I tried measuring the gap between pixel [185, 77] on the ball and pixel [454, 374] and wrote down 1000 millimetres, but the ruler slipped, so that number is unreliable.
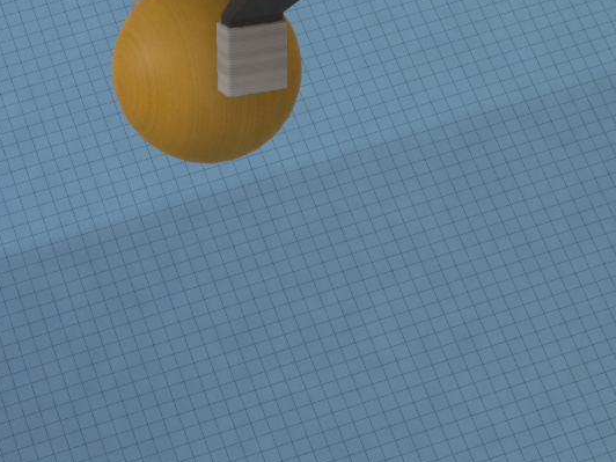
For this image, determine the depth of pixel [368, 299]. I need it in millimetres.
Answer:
1687
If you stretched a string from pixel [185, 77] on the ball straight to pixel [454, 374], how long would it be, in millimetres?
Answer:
957
